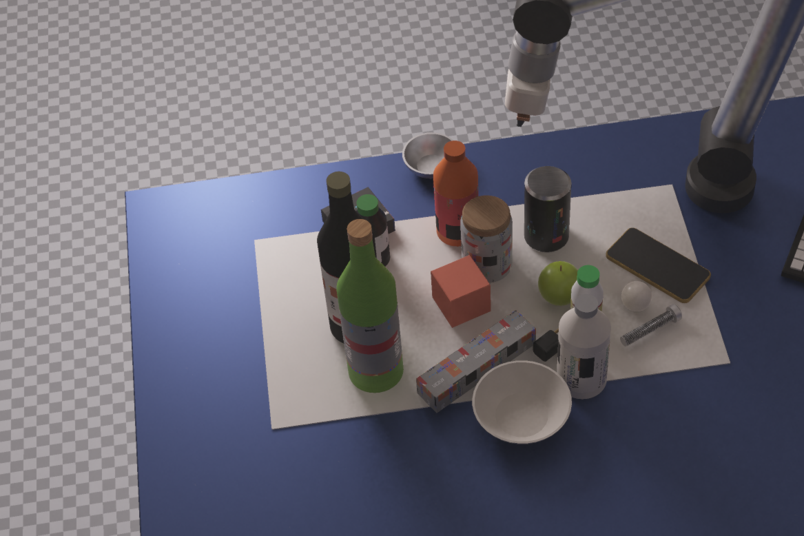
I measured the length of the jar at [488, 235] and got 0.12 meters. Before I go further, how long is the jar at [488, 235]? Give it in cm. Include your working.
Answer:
Physical size = 12.0 cm (your figure)
Answer: 12.0 cm
